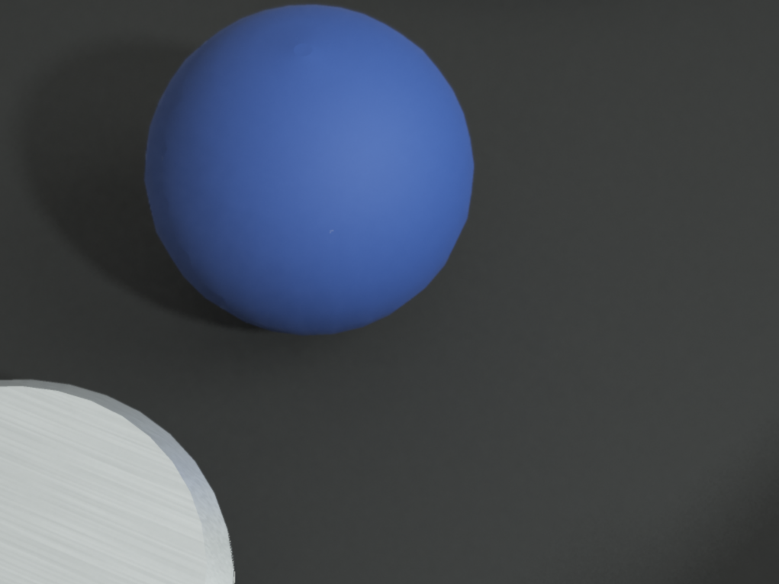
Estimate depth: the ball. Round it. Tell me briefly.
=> I'd say 24 cm.
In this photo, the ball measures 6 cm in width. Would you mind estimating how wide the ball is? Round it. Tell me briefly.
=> 6 cm wide.
